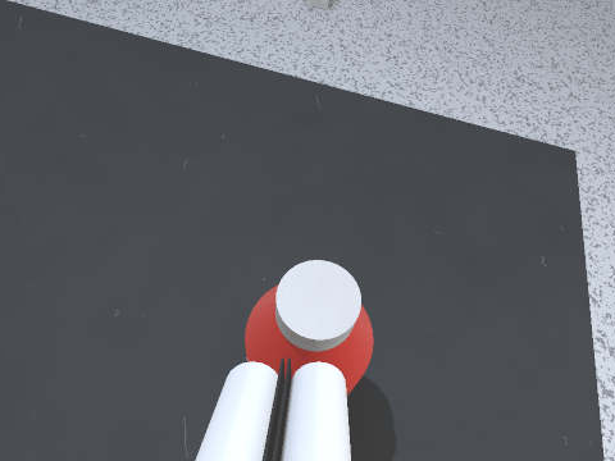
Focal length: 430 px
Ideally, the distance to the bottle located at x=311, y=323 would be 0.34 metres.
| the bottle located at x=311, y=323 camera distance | 0.147 metres |
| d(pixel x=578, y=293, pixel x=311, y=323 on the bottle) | 0.257 metres |
